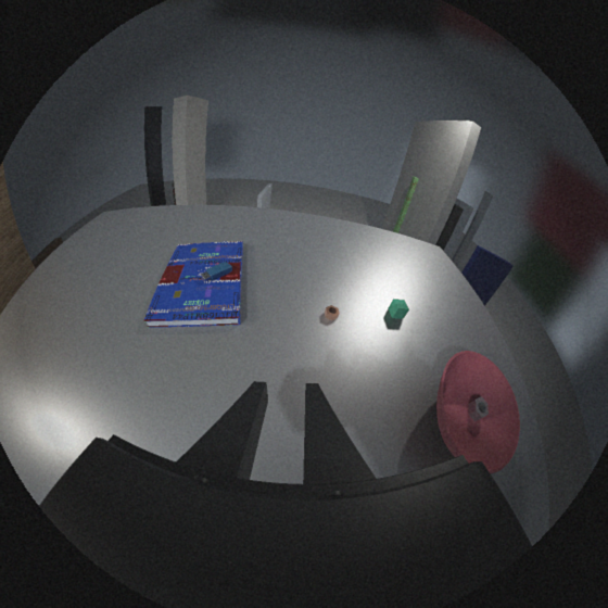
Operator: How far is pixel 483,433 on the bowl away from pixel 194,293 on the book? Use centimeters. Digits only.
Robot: 39.6
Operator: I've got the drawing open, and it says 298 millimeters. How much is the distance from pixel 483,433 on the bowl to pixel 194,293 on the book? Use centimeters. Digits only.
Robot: 29.8
